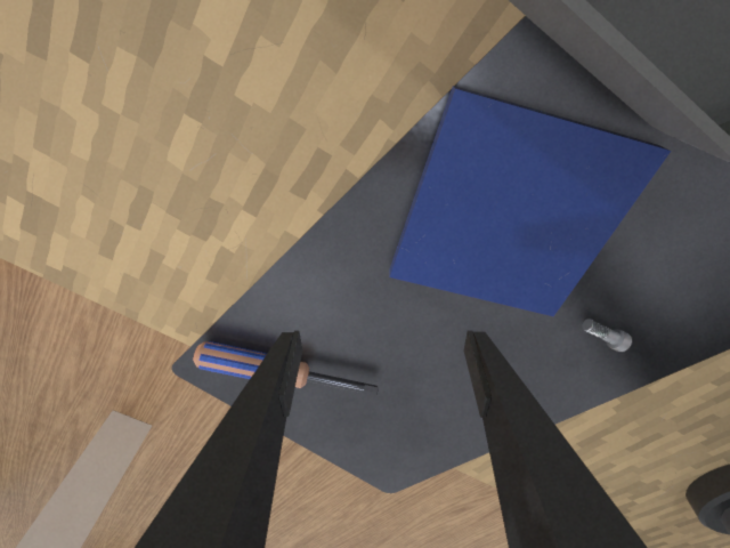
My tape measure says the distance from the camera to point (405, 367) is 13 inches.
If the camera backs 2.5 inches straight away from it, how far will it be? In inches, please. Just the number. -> 15.5
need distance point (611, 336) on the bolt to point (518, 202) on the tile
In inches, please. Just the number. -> 5.4
